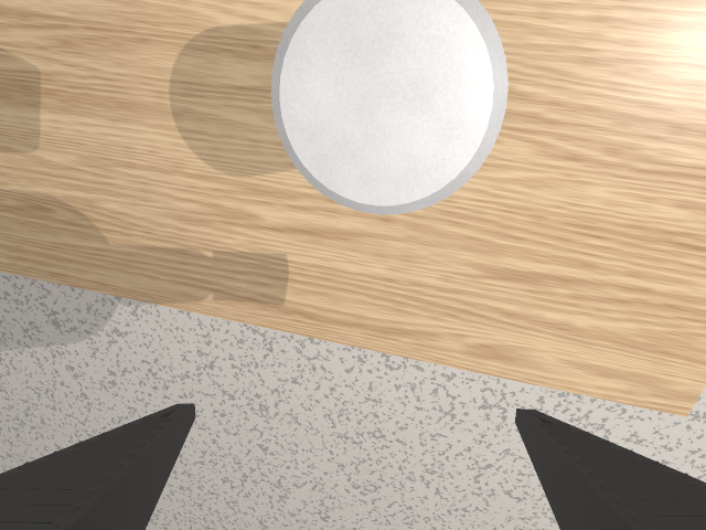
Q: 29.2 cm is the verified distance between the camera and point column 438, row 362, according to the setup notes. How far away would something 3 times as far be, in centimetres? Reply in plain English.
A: That would be 87.6 cm.
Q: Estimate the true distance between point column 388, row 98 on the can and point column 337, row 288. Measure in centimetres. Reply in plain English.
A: It comes to 17.9 cm.
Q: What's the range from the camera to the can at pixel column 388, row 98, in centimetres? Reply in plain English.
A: The depth is 11.7 cm.
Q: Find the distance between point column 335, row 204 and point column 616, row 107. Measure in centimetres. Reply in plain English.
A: It comes to 15.3 cm.
